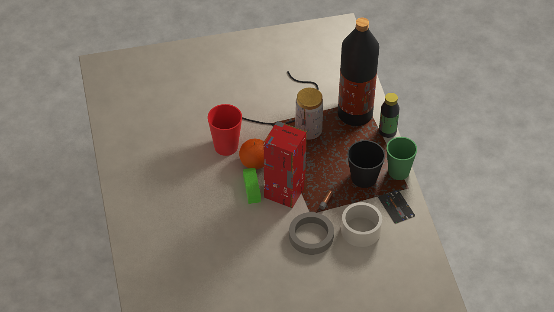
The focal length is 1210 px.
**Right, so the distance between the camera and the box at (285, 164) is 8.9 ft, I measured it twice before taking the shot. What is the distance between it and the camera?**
The depth is 8.9 ft.

